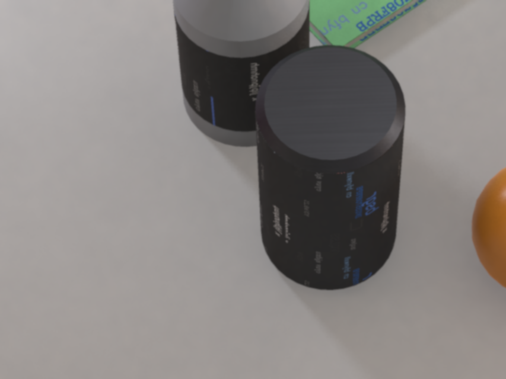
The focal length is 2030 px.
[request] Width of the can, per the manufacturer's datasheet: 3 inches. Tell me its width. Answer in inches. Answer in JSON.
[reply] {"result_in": 3}
